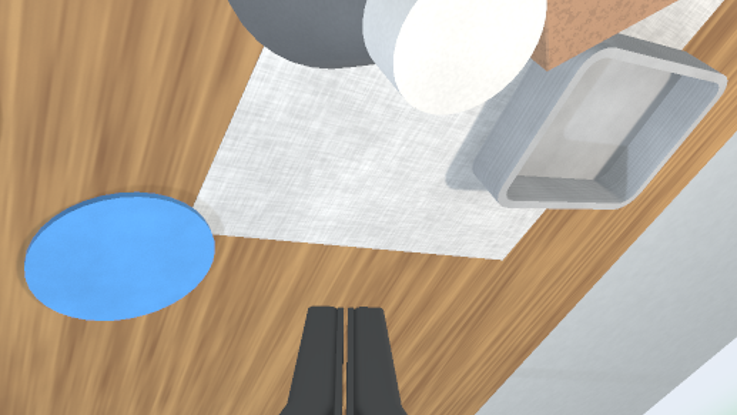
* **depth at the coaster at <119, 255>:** 31.2 centimeters
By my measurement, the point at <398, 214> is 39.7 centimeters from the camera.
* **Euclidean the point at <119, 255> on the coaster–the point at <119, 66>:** 11.8 centimeters
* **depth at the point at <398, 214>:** 39.7 centimeters
